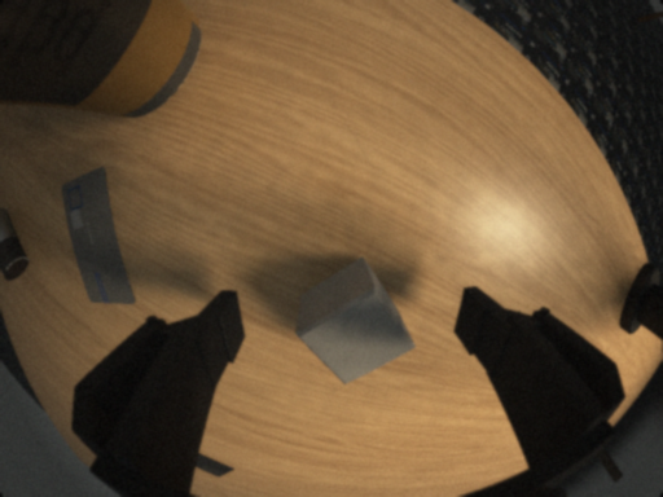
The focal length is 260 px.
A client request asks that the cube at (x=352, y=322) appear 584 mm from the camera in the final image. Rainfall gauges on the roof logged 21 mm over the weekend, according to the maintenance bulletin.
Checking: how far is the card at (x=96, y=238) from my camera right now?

111 mm

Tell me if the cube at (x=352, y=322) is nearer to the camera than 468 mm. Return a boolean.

true

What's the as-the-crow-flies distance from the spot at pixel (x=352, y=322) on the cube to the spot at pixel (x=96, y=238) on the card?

158 mm

